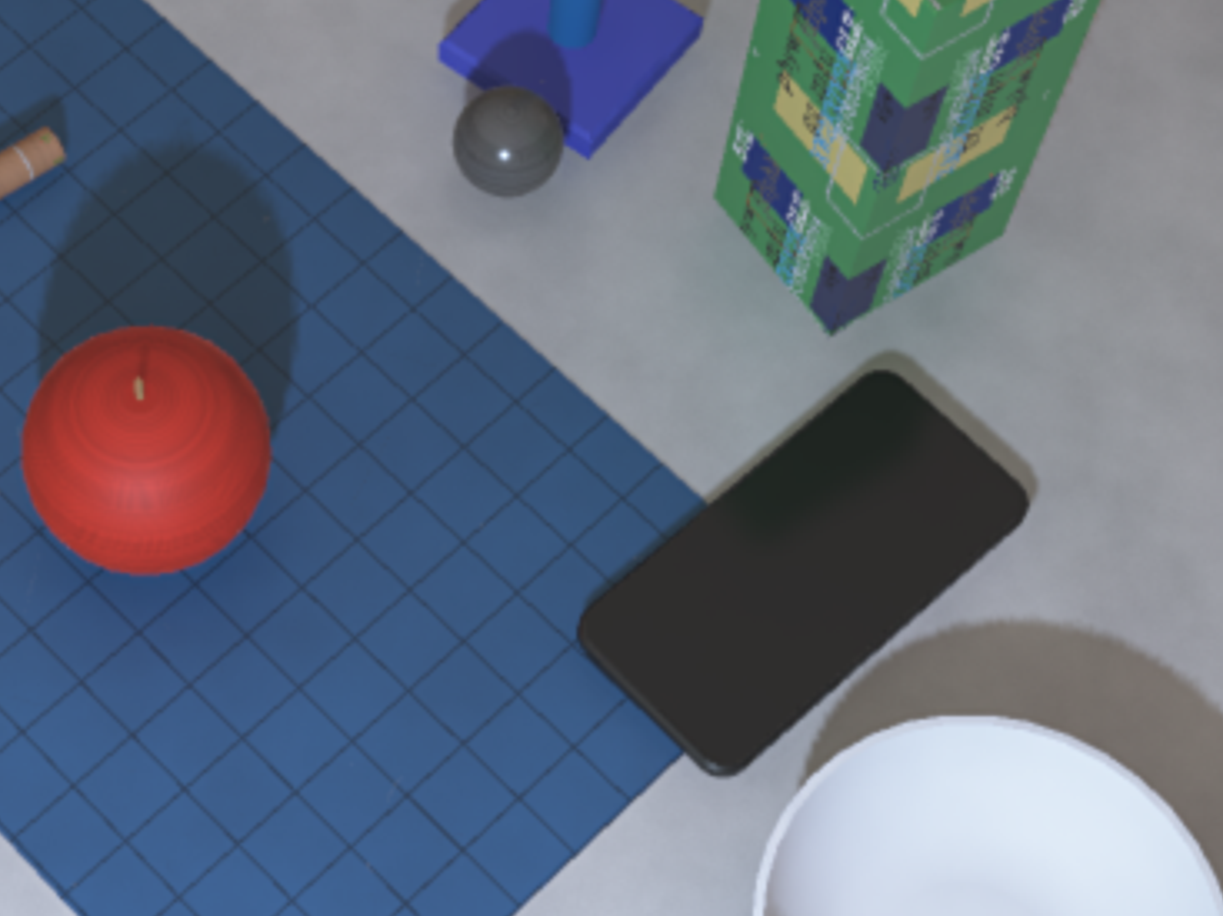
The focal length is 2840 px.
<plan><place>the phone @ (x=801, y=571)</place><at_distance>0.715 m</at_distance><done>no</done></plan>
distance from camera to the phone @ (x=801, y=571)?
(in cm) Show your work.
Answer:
Physical span ≈ 7.3 cm
Endpoints: (732, 488), (878, 652)
Span in the image = √((878 - 732)² + (652 - 488)²) = 220 px
Depth = focal length · physical span / span in the image = 2840 · 7.3 / 220 = 94.2 cm
